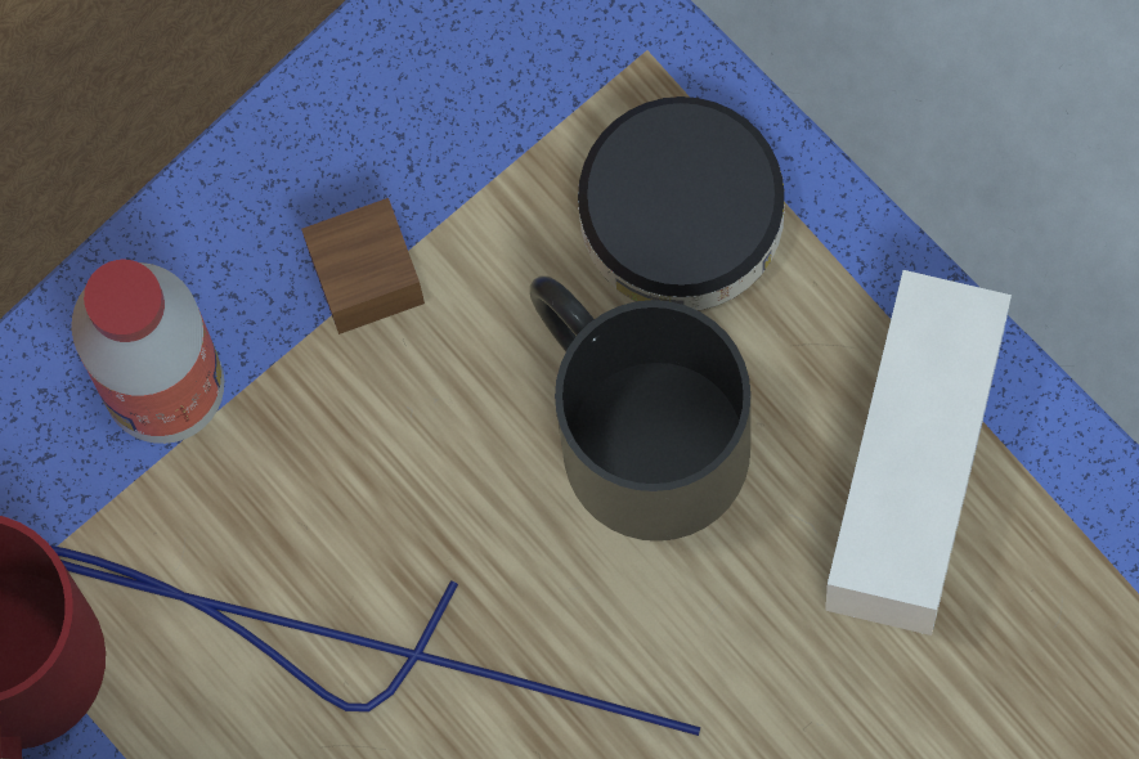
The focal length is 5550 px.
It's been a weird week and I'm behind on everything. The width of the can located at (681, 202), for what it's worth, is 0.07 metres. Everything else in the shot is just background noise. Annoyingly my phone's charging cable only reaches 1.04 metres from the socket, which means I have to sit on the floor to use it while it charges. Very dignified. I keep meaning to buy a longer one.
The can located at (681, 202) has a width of 0.07 metres.
